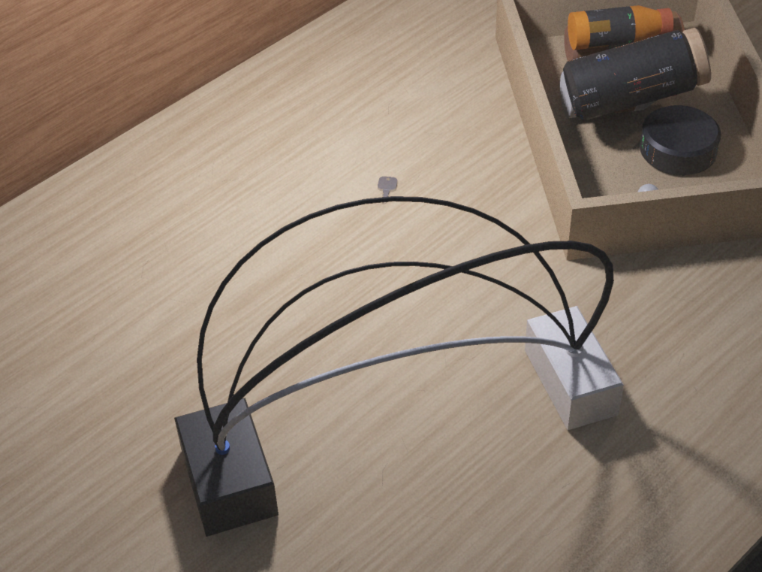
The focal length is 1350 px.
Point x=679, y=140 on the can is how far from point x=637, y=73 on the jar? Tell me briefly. My estimate is 0.09 metres.
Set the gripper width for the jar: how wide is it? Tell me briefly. Probably around 0.07 metres.
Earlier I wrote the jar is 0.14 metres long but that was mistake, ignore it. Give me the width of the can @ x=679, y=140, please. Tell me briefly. Somewhere near 0.08 metres.
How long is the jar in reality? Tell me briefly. About 0.15 metres.
